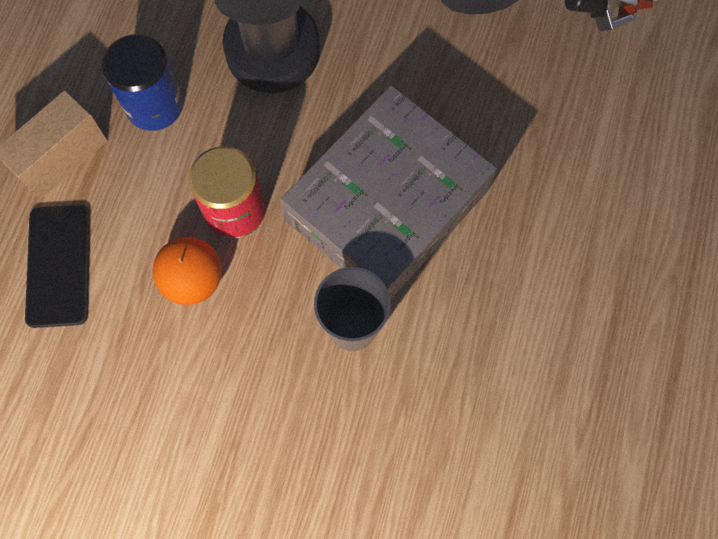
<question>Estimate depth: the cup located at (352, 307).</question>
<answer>1027 millimetres, roughly.</answer>
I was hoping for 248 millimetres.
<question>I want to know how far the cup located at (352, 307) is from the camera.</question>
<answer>Maybe 1027 millimetres.</answer>
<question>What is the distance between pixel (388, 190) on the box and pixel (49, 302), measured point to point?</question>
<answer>Looks like 416 millimetres.</answer>
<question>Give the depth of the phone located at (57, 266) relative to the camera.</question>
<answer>It's 1036 millimetres away.</answer>
